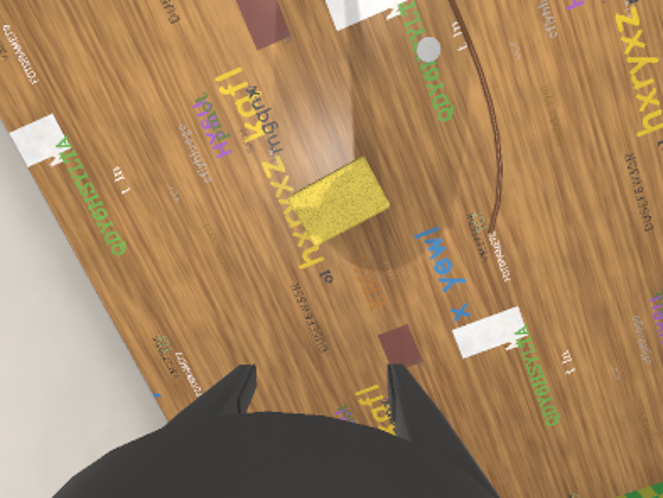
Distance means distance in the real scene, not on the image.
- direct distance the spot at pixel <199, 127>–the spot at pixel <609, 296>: 491 mm
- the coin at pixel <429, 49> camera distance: 401 mm
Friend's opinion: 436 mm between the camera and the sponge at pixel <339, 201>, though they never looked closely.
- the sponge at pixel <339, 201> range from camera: 406 mm
